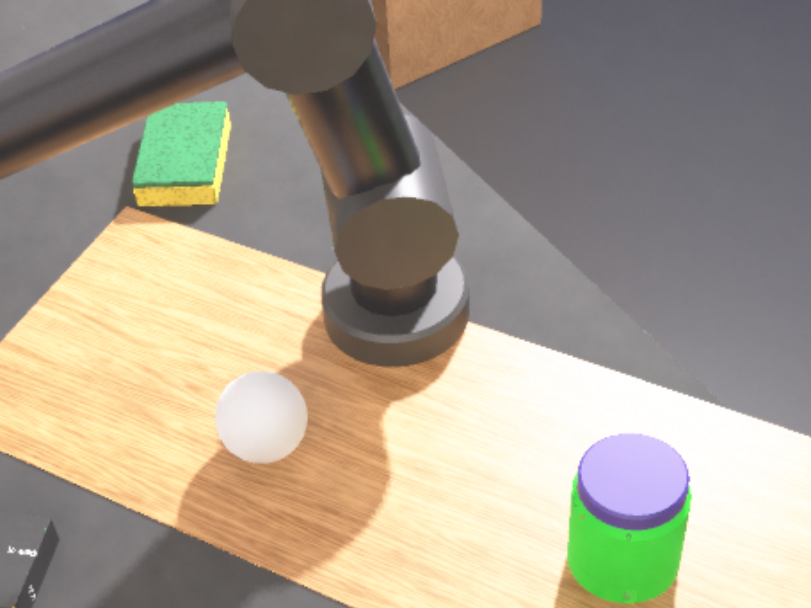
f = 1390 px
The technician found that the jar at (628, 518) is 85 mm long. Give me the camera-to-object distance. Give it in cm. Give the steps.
Actual span = 8.5 cm, as given
Edges: (623, 602), (636, 434)
Apparent span = sqrt((636 - 623)^2 + (602 - 434)^2) = 169 px
Distance from the camera = focal length * actual span / apparent span = 1390 * 8.5 / 169 = 69.9 cm
